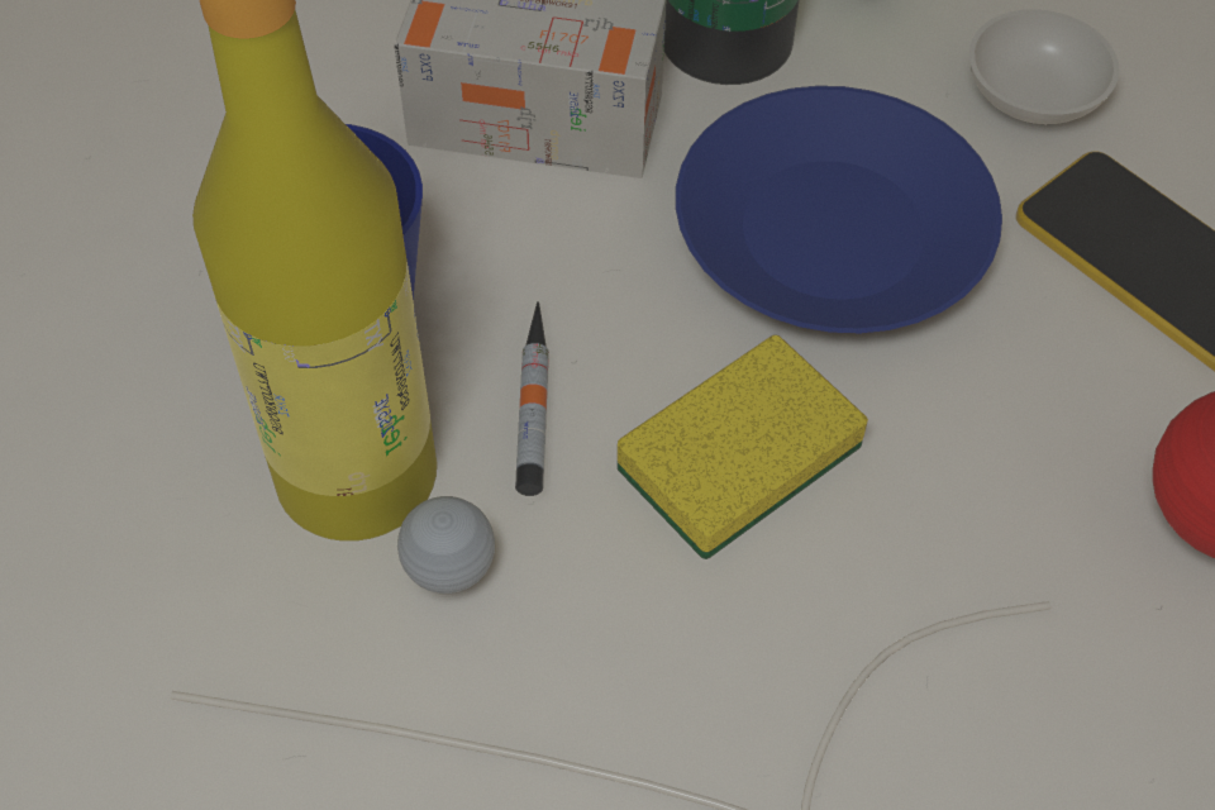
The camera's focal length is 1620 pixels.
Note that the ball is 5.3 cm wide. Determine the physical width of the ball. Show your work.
Physical size = 5.3 cm, as given
Answer: 5.3 cm
